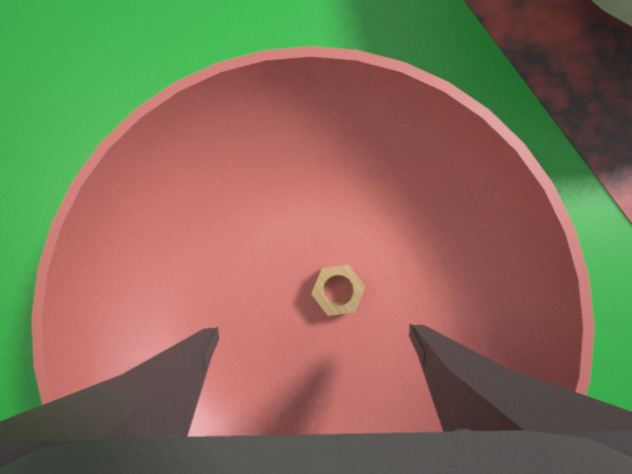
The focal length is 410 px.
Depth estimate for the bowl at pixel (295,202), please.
approximately 148 mm

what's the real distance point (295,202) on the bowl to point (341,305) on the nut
approximately 40 mm

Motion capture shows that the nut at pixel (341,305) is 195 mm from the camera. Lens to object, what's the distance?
195 mm

